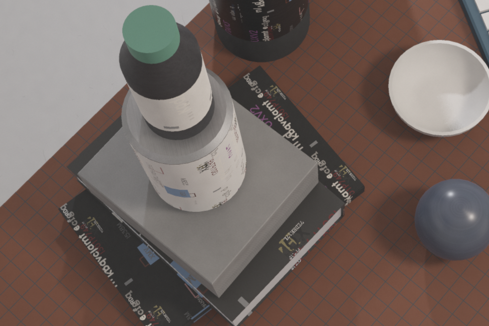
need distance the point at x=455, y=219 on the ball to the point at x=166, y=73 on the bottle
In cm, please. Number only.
29.4

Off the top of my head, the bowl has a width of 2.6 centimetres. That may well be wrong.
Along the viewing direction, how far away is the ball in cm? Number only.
73.4

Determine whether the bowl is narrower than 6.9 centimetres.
No

